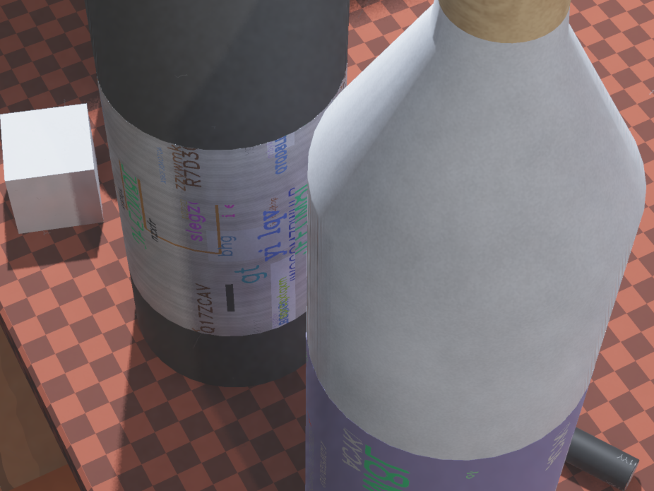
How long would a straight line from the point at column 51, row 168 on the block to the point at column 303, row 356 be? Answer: Approx. 13.6 cm.
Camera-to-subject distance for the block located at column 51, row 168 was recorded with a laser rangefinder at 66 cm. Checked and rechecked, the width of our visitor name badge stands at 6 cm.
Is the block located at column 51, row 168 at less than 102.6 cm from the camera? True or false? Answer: True.
